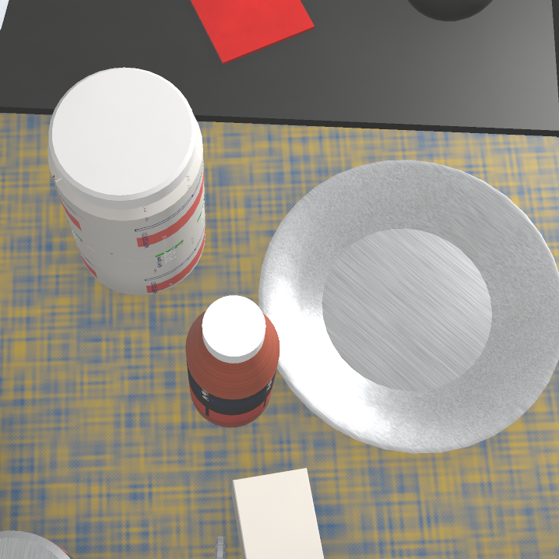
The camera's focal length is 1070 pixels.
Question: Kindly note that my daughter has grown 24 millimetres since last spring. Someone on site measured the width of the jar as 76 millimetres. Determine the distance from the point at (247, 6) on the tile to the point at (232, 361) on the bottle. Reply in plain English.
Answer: Straight line: 296 millimetres.

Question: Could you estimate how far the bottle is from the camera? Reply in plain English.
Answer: That's 519 millimetres.

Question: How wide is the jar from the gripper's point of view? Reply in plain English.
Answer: 76 millimetres wide.

